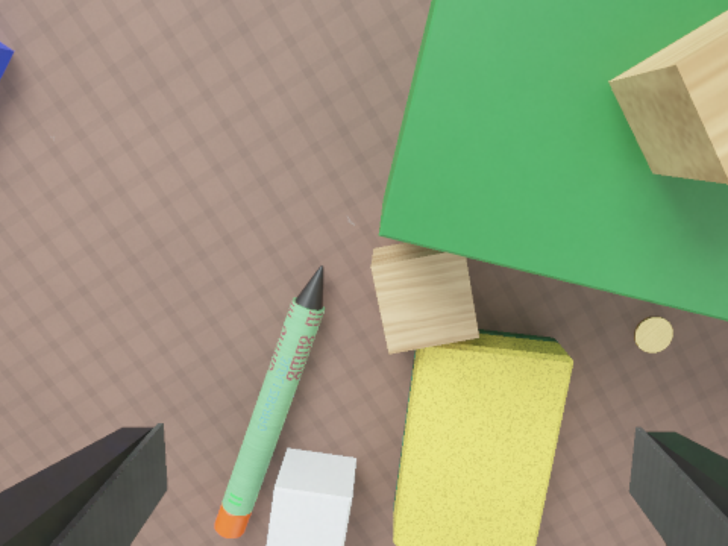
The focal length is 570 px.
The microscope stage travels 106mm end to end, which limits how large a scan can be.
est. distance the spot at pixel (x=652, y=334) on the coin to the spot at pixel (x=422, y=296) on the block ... 120mm
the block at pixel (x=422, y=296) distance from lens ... 226mm
